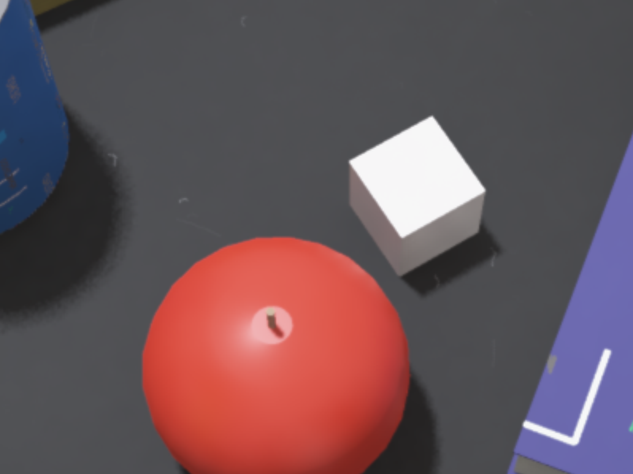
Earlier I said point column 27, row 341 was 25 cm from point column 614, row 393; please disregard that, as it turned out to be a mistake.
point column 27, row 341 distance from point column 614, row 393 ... 18.9 cm
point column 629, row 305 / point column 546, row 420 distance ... 4.7 cm
